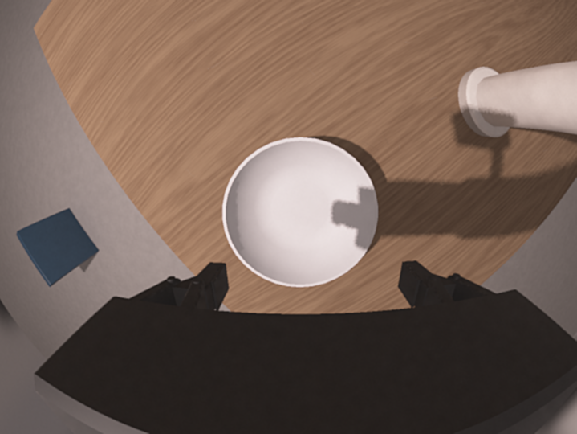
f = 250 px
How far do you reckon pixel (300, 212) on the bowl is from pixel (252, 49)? It's about 19cm.
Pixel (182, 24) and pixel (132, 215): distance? I'd say 132cm.
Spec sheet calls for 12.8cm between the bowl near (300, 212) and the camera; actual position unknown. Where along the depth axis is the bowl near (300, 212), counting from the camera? Close to 27.4cm.
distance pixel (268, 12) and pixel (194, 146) Close to 17.6cm.
